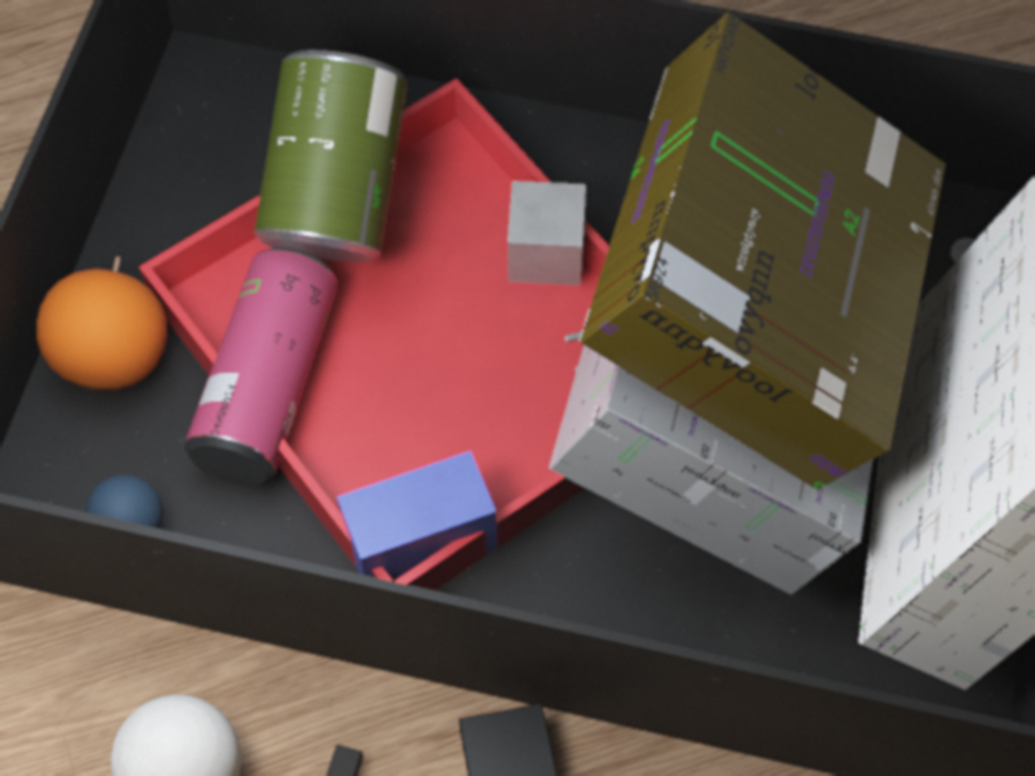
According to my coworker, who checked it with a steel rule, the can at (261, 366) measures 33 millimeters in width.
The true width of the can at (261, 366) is 33 millimeters.
